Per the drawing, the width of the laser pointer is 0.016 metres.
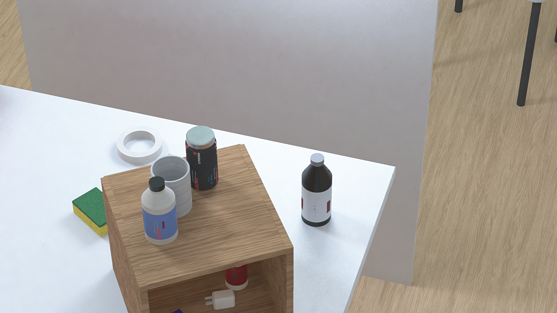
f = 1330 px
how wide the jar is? 0.06 metres
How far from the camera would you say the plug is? 2.75 metres
